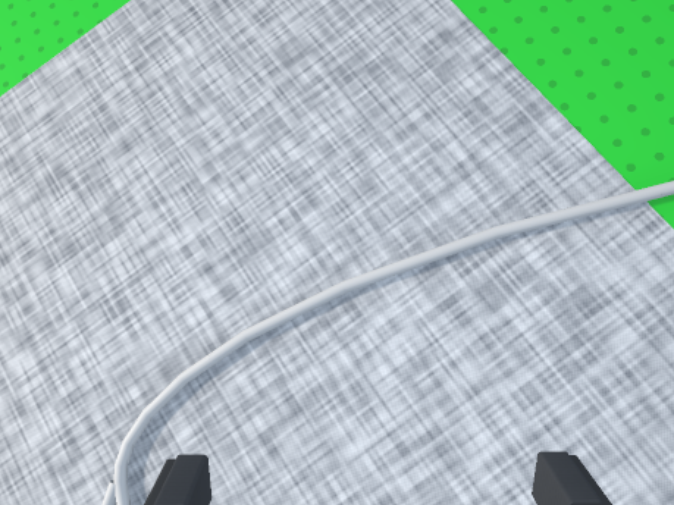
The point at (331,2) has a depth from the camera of 28 cm.
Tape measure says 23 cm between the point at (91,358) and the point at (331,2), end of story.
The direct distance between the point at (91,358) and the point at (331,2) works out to 23 cm.
